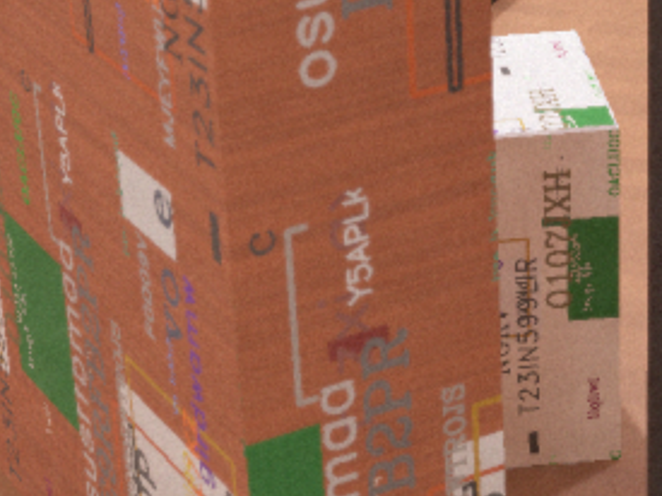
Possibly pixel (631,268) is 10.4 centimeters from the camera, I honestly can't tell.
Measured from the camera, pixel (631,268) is 69.3 centimeters away.
